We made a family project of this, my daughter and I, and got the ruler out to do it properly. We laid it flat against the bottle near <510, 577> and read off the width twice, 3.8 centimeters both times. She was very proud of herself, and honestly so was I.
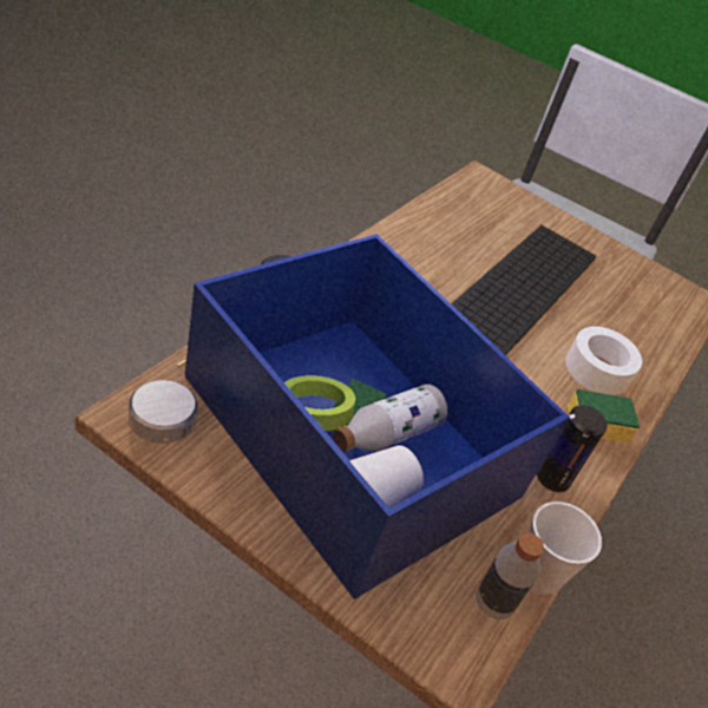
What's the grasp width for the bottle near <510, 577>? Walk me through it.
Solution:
Physical size ≈ 3.8 cm (as stated)
There's nothing to calculate: the width is 3.8 cm.
